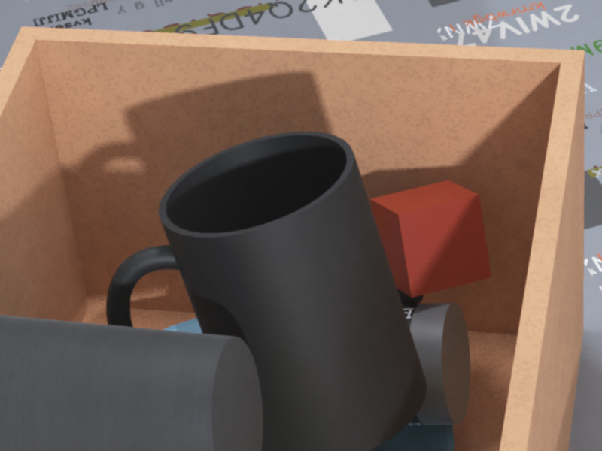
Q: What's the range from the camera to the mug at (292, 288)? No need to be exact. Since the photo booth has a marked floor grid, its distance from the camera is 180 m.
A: About 0.85 m, going by the photo. Is 180 m a typo?
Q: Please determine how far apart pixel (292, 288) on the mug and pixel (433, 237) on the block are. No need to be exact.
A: 0.12 m
